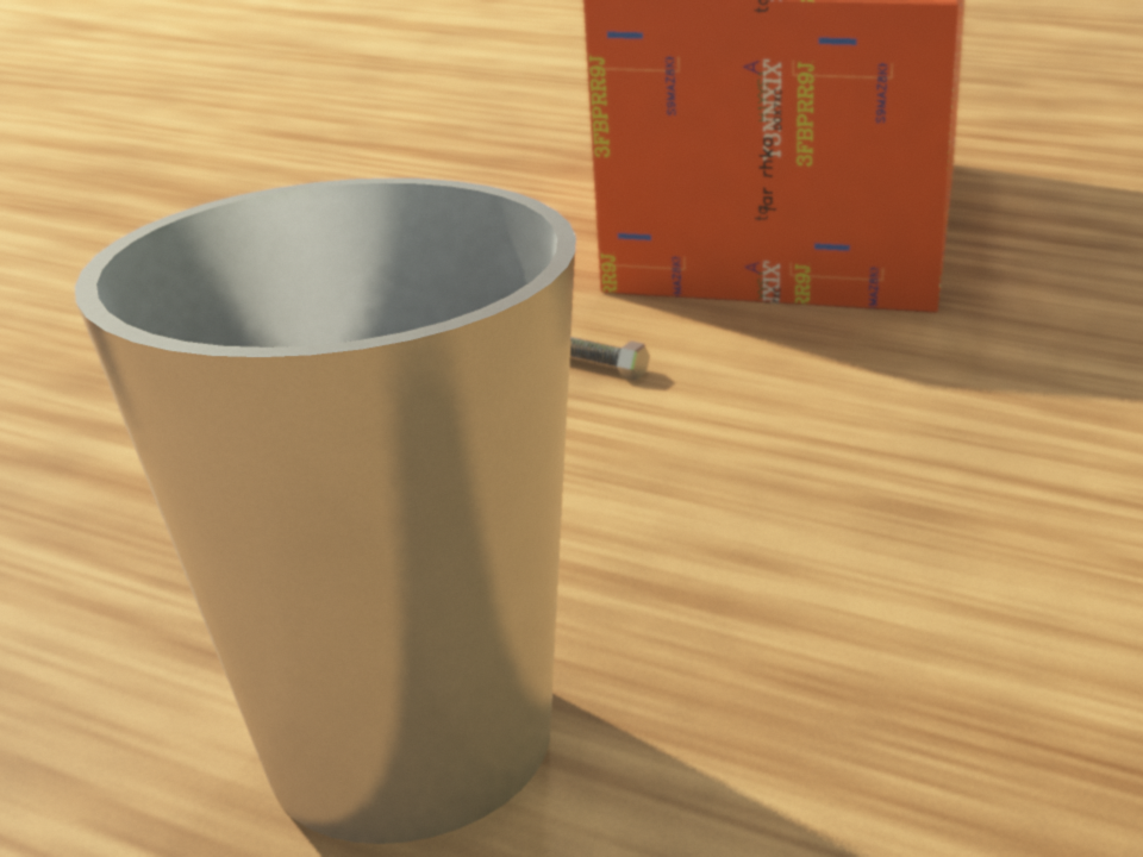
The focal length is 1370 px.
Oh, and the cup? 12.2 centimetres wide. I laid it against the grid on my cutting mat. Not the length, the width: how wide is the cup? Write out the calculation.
Real span = 12.2 cm, as given
So the width is 12.2 cm.
